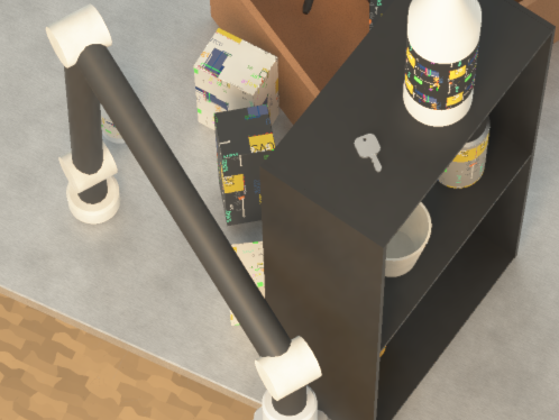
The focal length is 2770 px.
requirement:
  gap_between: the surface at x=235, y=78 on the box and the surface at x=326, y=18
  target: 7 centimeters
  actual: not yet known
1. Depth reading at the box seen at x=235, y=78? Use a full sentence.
The z-distance from the camera to the box seen at x=235, y=78 is 358 centimeters.
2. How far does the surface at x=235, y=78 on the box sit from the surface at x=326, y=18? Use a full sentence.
A straight line from the surface at x=235, y=78 on the box to the surface at x=326, y=18 would be 27 centimeters long.
